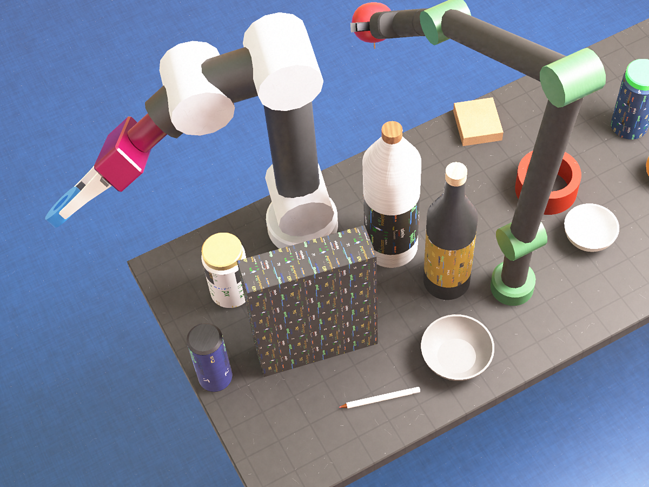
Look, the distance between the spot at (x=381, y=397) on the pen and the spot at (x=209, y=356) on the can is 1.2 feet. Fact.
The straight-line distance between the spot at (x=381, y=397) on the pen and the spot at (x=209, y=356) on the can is 1.2 feet.
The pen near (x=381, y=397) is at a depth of 7.5 feet.
